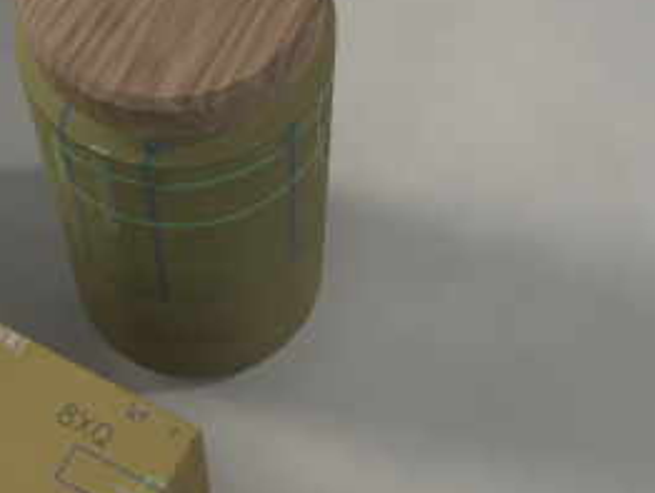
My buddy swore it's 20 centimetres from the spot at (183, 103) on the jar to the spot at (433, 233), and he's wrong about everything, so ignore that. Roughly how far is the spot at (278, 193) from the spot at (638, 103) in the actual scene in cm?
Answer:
Roughly 16 centimetres.
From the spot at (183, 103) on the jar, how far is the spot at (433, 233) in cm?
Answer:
It comes to 17 centimetres.
